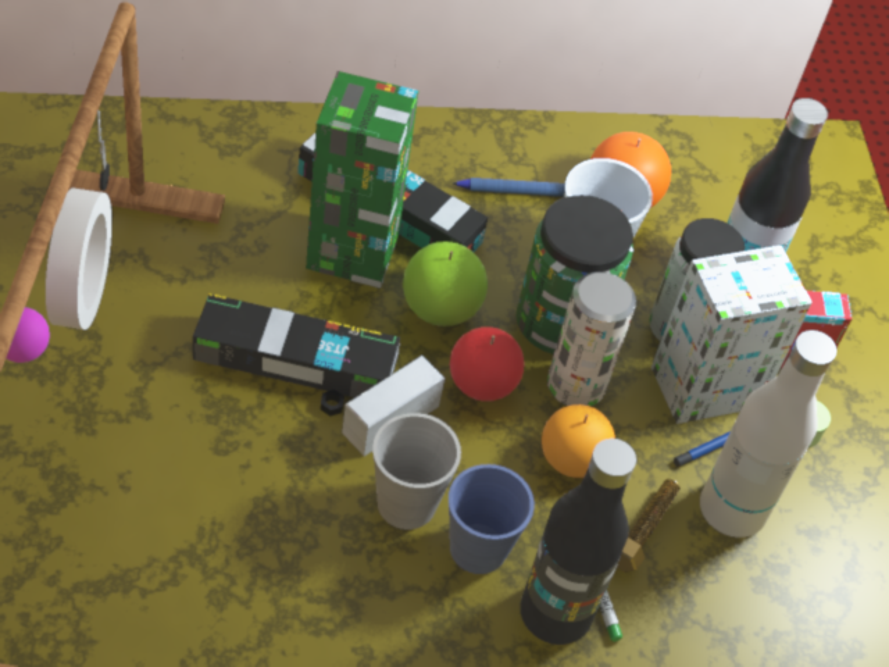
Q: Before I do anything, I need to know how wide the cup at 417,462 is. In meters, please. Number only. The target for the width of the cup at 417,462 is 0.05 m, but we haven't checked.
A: 0.07
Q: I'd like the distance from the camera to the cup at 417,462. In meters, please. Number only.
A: 1.29
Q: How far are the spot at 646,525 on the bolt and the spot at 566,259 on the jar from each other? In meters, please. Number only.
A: 0.23
